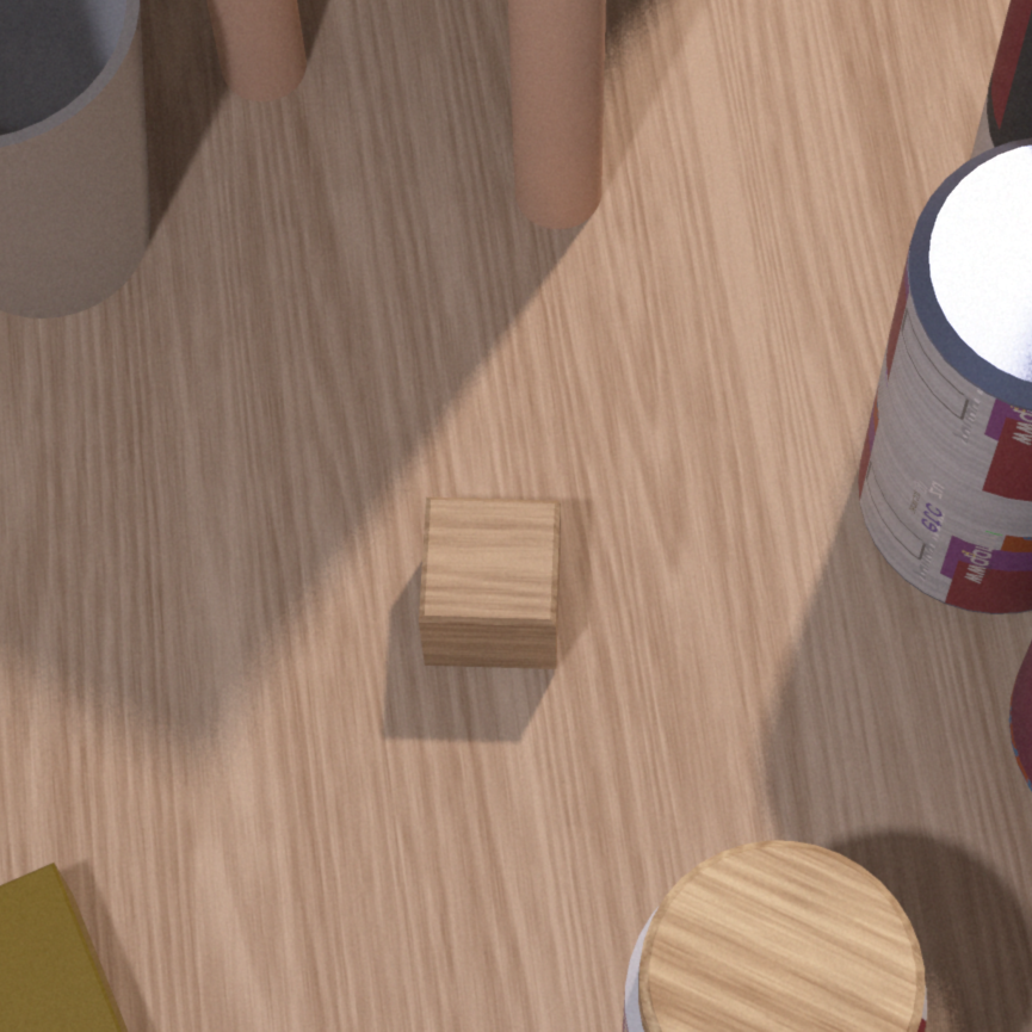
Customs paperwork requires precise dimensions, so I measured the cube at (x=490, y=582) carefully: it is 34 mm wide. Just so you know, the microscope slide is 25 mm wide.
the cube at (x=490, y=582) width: 34 mm
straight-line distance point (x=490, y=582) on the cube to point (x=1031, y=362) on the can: 155 mm
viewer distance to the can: 626 mm
